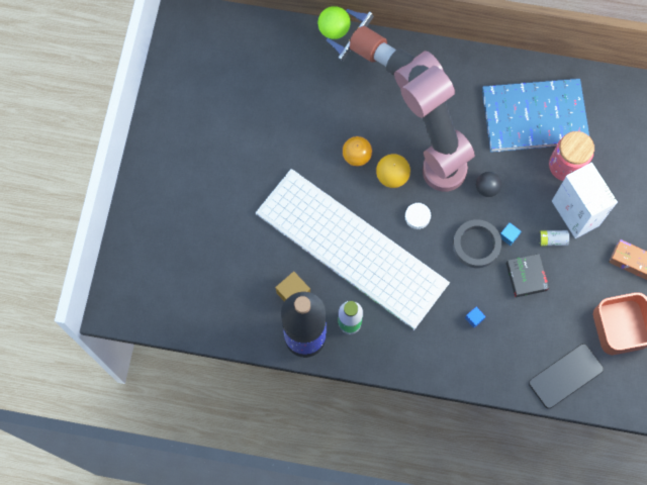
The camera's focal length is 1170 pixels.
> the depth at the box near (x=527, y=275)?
Approx. 2.52 metres.
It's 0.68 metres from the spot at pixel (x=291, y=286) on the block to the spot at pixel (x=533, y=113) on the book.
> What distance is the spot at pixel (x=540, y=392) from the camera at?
Approx. 2.46 metres.
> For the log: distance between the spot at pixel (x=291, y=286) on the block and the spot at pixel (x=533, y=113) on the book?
0.68 metres.
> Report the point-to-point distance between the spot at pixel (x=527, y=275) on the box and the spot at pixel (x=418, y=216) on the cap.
Approx. 0.27 metres.
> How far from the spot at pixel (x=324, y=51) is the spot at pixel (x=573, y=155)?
Approx. 0.63 metres.
